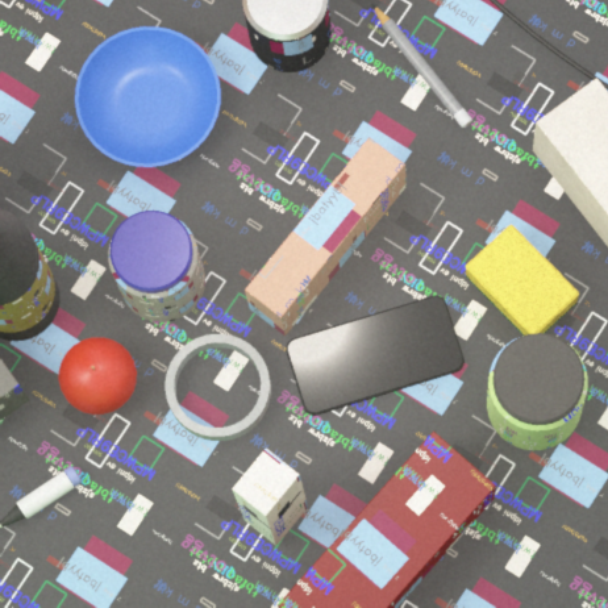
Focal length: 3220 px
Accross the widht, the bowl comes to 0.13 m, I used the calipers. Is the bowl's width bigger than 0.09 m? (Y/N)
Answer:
Y
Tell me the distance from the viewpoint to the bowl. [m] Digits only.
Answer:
2.92
